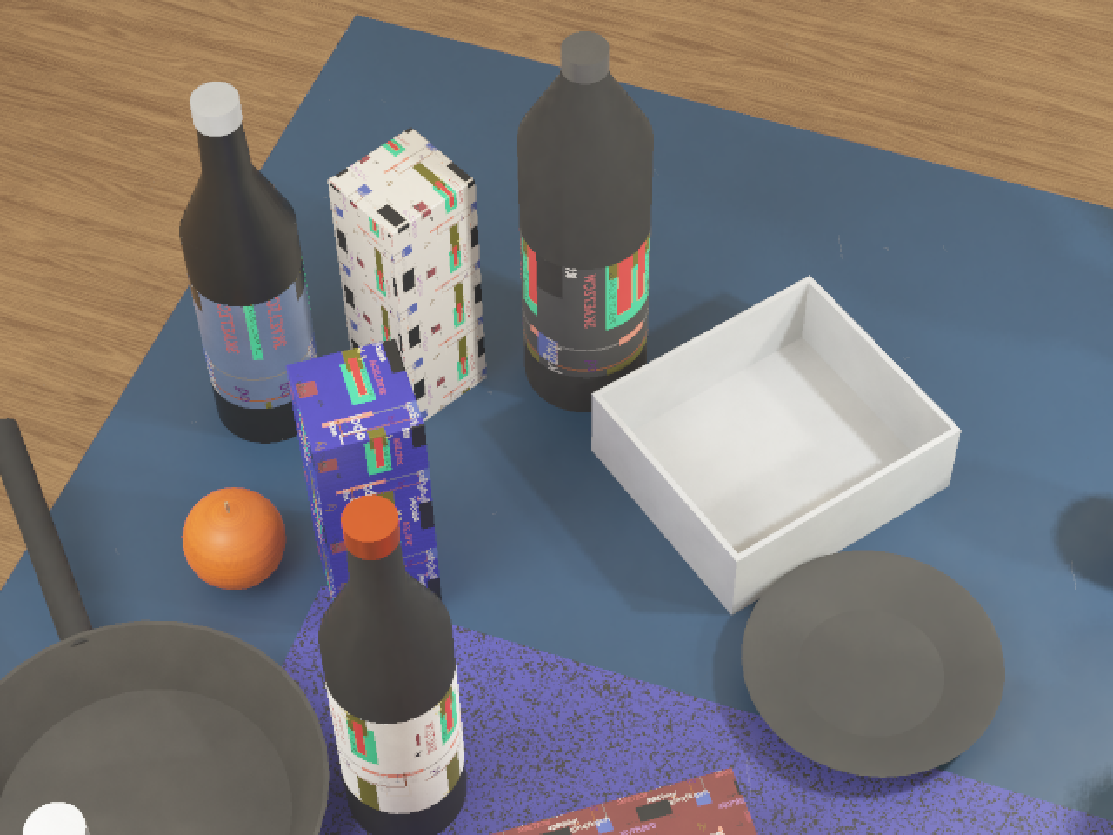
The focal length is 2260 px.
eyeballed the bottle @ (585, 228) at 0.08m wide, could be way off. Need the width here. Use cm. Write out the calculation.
Depth: about 147.5 cm
Endpoints: (520, 221), (651, 221)
Span in the image = 651 - 520 = 131 px
Physical span = depth * span in the image / focal length = 147.5 * 131 / 2260 = 8.5 cm
